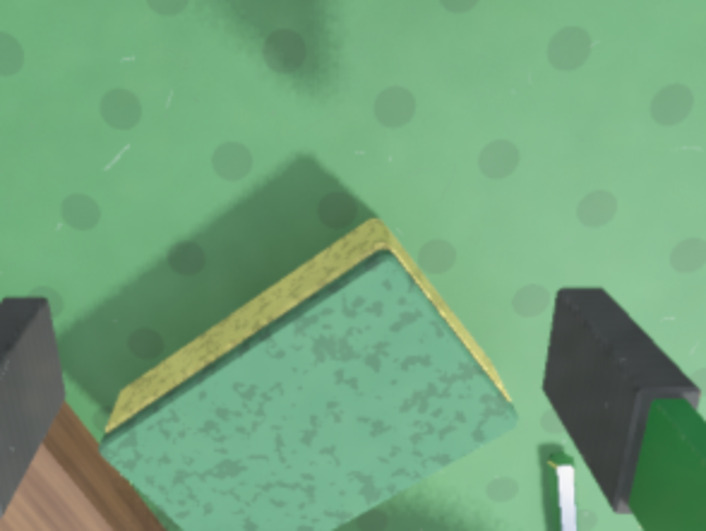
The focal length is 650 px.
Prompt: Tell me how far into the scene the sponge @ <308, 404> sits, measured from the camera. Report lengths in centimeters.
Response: about 16.4 centimetres

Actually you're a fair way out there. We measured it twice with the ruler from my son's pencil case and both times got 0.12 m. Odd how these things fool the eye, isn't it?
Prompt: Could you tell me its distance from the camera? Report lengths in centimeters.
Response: 12 centimetres

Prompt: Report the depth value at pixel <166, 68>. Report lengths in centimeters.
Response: about 11 centimetres

